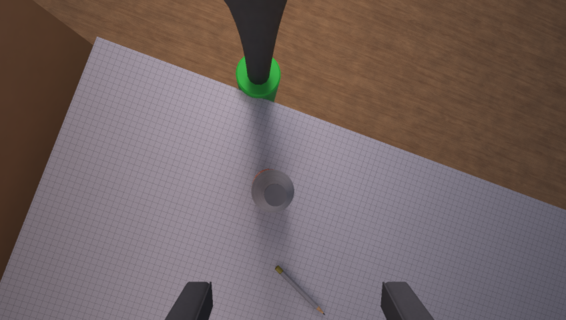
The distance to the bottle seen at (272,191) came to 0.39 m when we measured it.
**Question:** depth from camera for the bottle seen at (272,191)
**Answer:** 0.39 m.

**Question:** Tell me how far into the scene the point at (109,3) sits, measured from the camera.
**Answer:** The depth is 1.262 m.

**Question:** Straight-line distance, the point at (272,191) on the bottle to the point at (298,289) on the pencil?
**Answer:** Straight line: 0.3 m.

